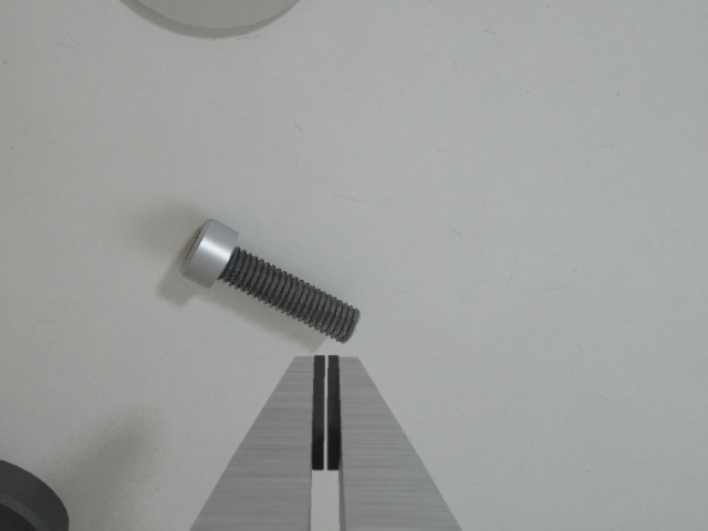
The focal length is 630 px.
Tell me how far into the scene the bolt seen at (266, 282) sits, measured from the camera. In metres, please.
0.24 meters.
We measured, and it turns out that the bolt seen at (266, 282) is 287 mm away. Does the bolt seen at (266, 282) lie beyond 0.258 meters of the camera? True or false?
True.
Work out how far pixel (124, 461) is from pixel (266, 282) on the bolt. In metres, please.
0.174 meters.
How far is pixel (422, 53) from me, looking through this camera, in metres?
0.254 meters.
